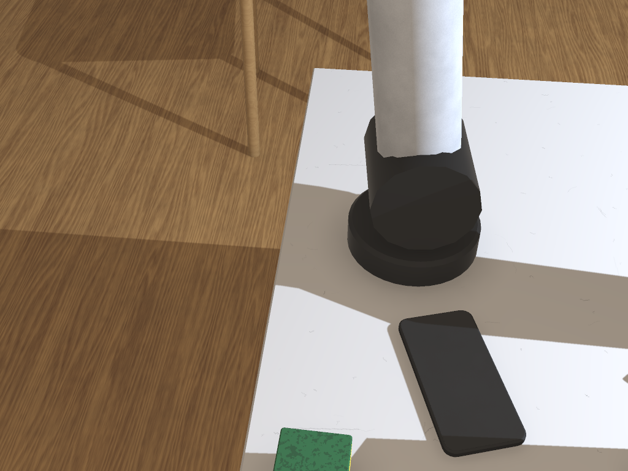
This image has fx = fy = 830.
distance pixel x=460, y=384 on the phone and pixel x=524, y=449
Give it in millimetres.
77 millimeters
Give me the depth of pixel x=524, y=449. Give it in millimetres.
700 millimeters
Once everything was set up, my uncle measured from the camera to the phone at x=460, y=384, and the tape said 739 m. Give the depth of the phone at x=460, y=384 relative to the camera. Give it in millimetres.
About 739 millimeters, going by the photo. Is 739 m a typo?
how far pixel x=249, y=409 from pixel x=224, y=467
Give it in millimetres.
121 millimeters
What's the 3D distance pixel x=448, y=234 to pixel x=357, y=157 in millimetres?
227 millimeters
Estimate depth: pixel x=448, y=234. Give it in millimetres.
801 millimeters
